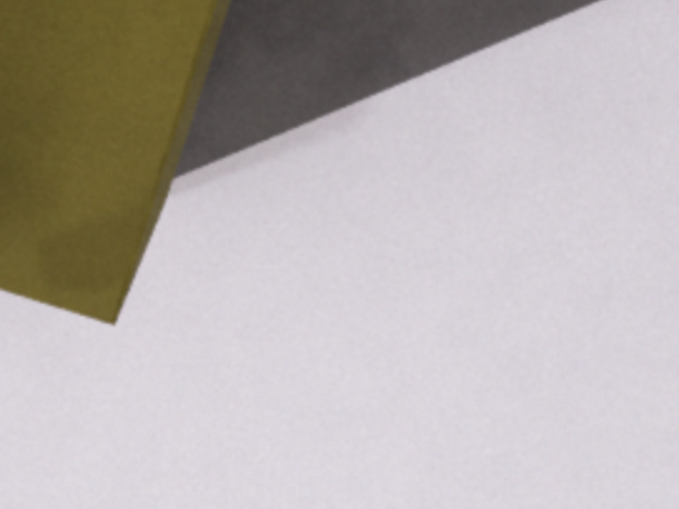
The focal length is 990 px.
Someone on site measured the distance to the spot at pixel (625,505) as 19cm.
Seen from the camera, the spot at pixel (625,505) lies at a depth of 19cm.
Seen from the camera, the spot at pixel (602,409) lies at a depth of 18cm.
